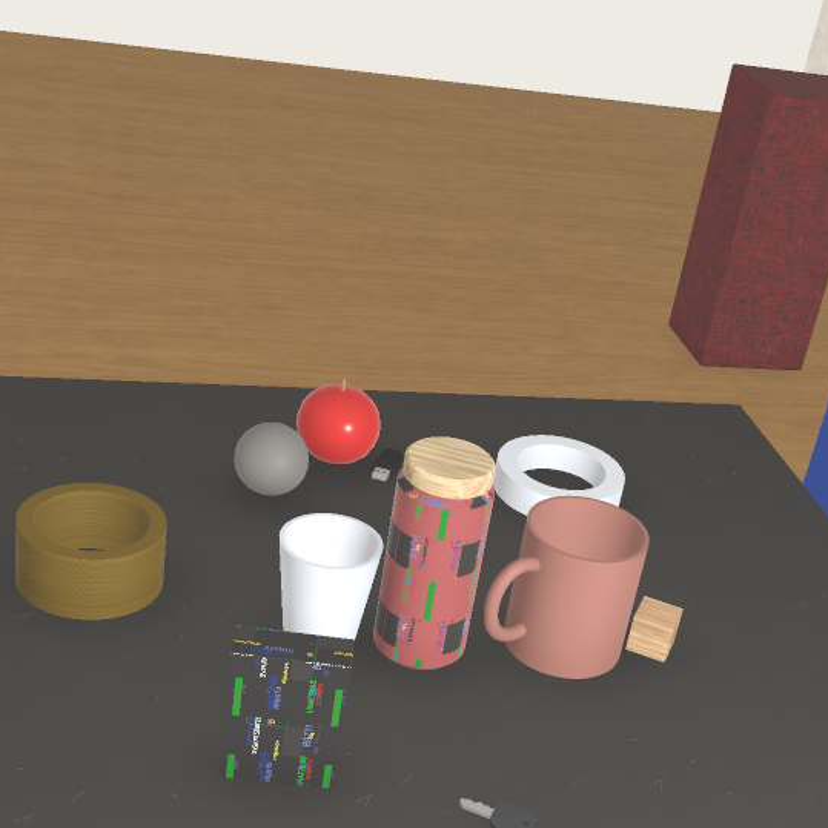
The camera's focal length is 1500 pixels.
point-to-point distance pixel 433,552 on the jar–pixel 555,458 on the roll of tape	347 mm
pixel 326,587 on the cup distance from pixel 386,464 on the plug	281 mm
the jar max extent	159 mm
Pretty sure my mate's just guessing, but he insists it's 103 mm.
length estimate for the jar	159 mm
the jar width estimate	62 mm
